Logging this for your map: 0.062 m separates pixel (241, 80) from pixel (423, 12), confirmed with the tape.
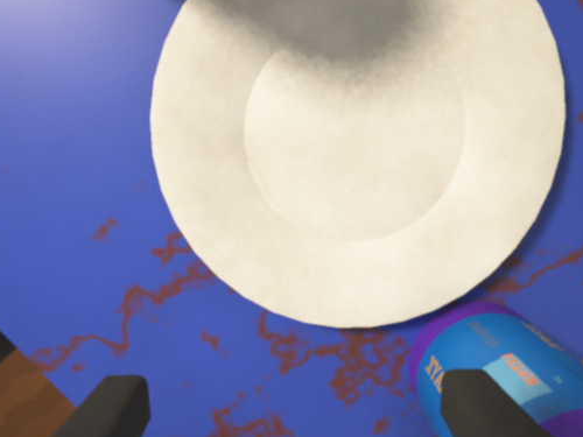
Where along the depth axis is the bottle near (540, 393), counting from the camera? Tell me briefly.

Depth: 0.117 m.

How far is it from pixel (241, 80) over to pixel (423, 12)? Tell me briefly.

It's 0.062 m.

